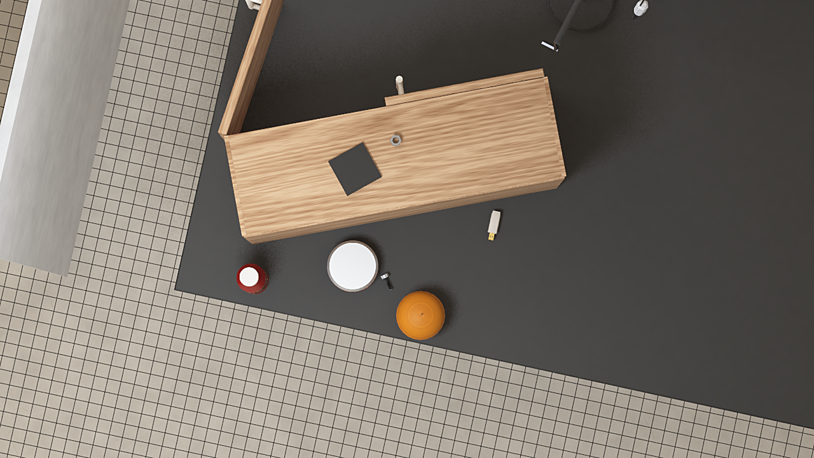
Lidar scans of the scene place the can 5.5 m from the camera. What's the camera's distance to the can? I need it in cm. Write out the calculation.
Depth = 550.0 cm (given)
So the depth is 550.0 cm.
